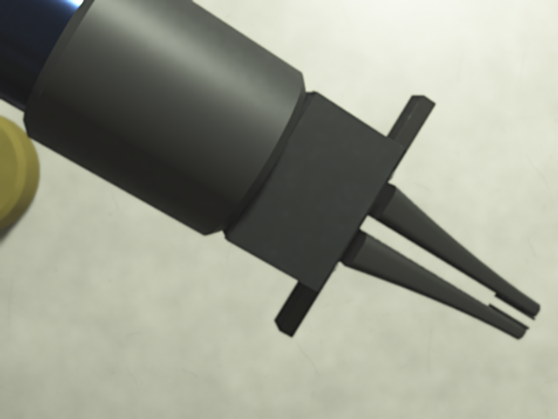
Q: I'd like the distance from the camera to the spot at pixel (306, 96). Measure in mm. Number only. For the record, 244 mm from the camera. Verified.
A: 244
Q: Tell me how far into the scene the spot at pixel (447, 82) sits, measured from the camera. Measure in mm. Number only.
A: 573
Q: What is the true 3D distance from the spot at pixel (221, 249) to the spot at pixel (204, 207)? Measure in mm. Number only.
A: 335
